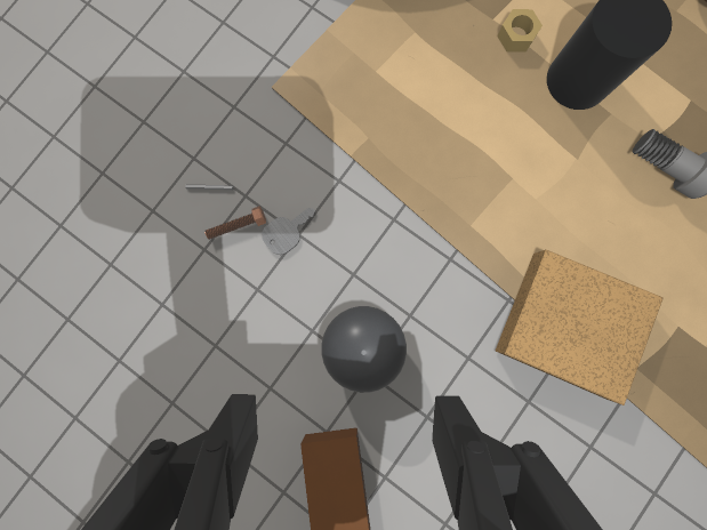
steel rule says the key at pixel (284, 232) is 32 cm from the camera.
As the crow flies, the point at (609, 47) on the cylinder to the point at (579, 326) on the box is 17.5 cm.
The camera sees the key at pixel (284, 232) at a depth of 32 cm.
